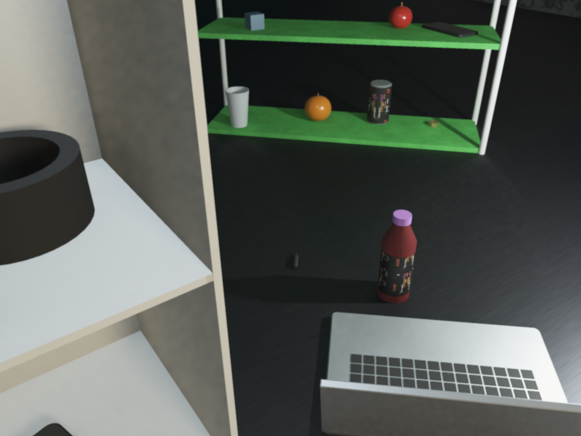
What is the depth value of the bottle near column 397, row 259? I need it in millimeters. The scene depth at the bottle near column 397, row 259 is 842 mm.
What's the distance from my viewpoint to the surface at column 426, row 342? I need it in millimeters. In camera coordinates, the surface at column 426, row 342 has a depth of 797 mm.
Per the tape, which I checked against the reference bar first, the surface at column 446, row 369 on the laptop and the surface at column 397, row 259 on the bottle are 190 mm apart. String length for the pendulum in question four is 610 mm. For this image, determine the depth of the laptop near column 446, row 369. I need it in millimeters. The range from the camera to the laptop near column 446, row 369 is 762 mm.
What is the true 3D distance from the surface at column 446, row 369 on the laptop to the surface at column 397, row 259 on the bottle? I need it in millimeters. From the surface at column 446, row 369 on the laptop to the surface at column 397, row 259 on the bottle it is 190 mm.
